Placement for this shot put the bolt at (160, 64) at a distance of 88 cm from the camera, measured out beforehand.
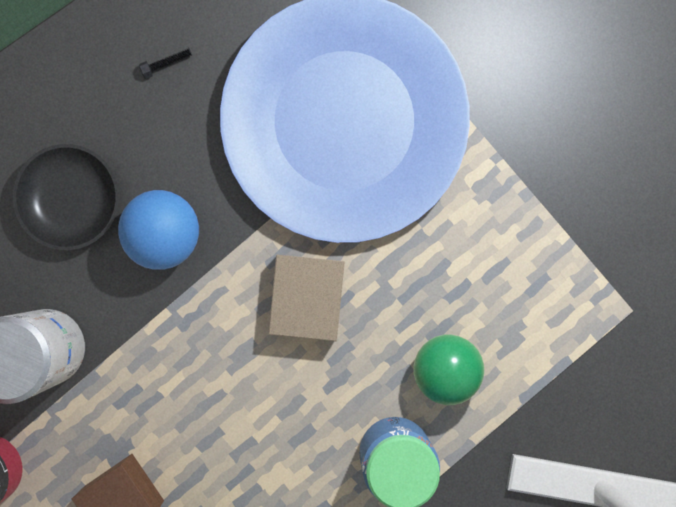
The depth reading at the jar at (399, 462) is 79.3 cm.
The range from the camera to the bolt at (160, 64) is 88 cm.
